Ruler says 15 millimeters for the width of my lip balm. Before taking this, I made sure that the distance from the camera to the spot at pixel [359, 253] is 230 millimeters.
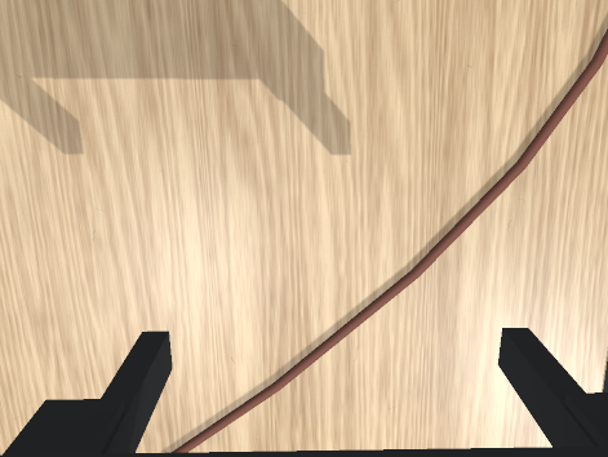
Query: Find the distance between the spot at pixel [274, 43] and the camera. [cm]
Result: 20.9 centimeters.
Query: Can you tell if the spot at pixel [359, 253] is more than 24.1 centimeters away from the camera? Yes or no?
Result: No
